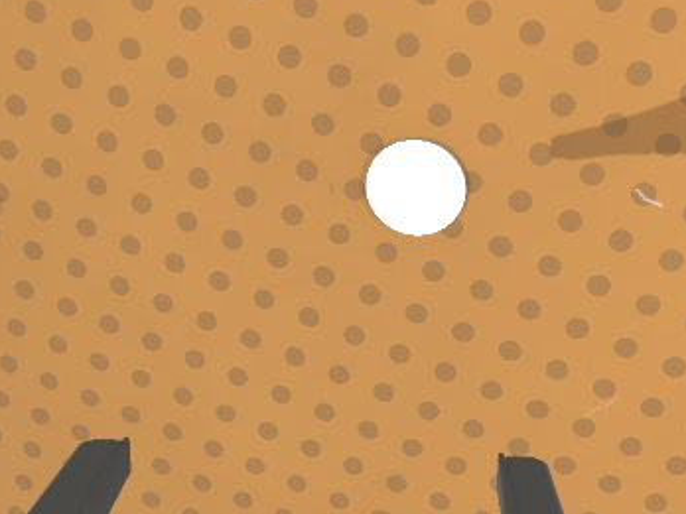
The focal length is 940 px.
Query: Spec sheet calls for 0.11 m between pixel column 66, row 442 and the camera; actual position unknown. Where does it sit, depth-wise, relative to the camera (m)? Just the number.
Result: 0.285
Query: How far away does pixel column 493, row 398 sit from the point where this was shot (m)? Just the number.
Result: 0.249
